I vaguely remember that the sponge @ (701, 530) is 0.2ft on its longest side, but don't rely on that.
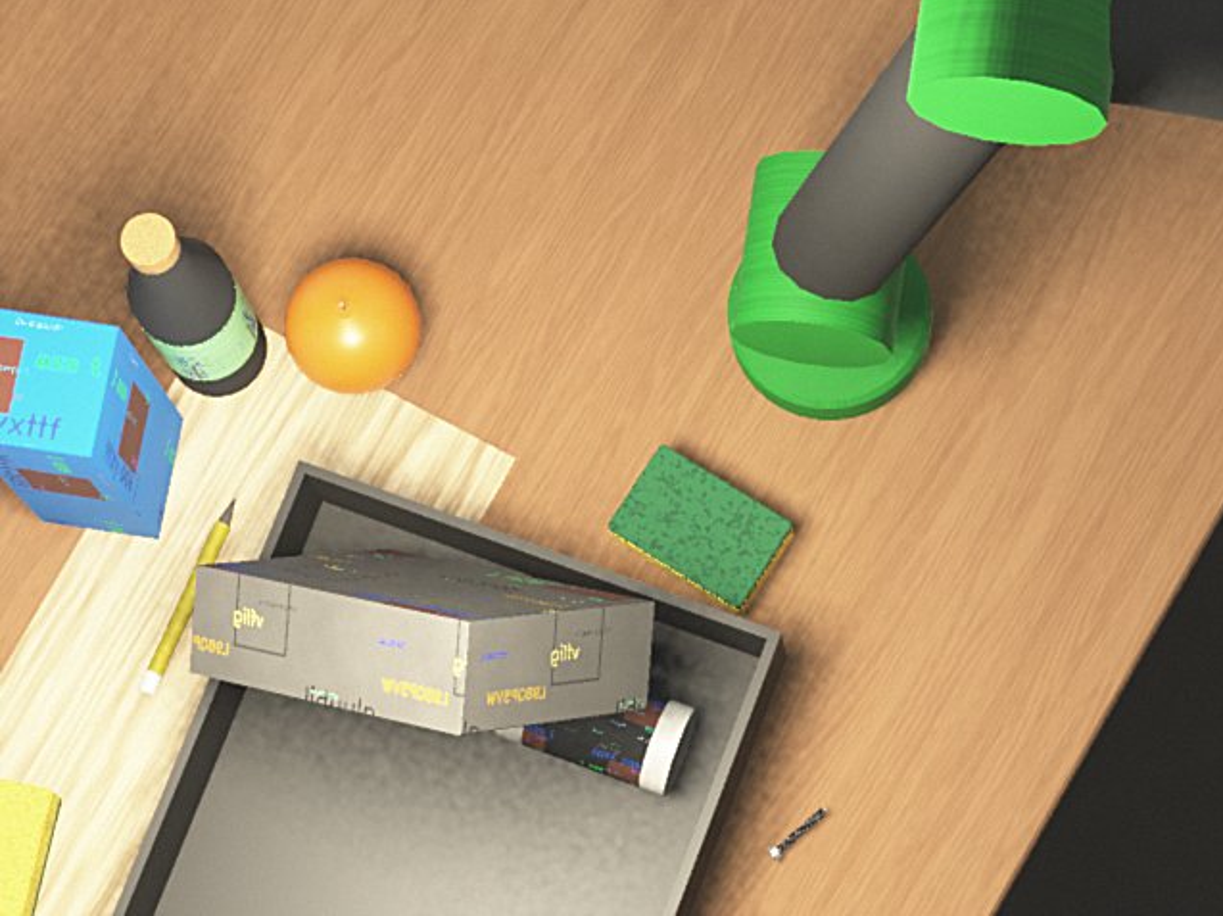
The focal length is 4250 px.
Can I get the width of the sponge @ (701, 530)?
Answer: 0.2ft
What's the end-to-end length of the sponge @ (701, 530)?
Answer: 0.3ft
